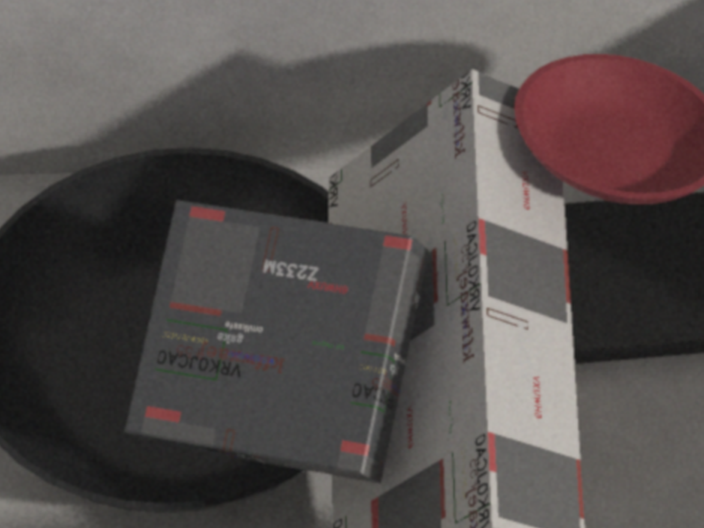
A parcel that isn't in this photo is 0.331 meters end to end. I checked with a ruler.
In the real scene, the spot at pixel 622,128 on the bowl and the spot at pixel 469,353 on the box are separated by 0.119 meters, point to point.
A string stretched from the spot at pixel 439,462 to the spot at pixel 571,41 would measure 0.219 meters.
